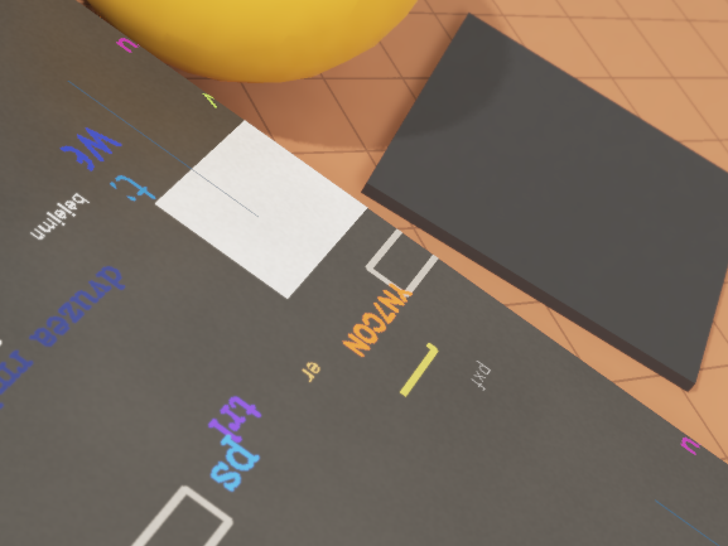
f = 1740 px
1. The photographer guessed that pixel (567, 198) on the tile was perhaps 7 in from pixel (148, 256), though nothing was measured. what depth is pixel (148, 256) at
8.9 in
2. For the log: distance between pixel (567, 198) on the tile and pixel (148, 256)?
3.9 in
